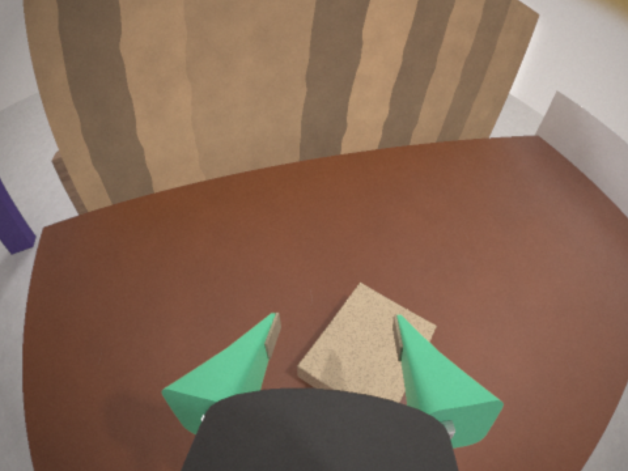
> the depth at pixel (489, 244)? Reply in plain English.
The camera sees pixel (489, 244) at a depth of 369 mm.
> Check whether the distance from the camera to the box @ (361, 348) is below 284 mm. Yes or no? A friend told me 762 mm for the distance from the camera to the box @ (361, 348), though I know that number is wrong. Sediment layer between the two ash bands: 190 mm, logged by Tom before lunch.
Yes
